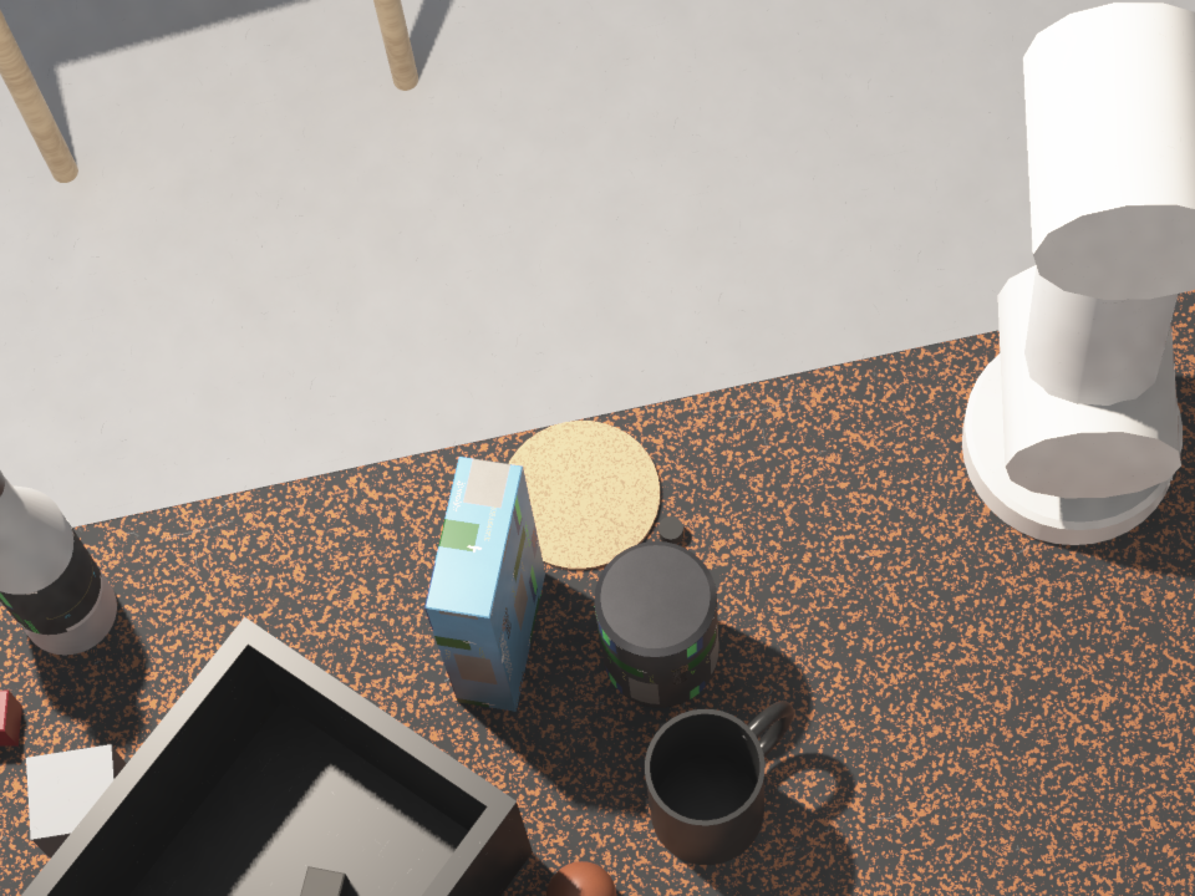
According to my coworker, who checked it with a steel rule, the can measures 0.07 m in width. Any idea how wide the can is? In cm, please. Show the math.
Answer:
Actual size = 7.0 cm (as stated)
Answer: 7.0 cm
